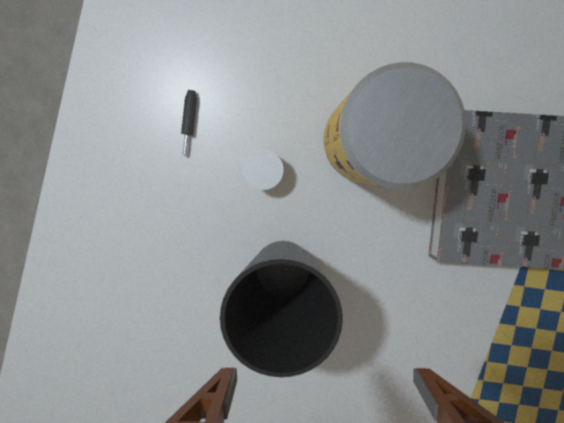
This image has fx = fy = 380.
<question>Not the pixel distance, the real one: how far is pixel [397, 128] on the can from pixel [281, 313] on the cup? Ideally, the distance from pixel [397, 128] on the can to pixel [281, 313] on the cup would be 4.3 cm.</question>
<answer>17.2 cm</answer>
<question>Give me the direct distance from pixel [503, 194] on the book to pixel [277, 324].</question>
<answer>21.2 cm</answer>
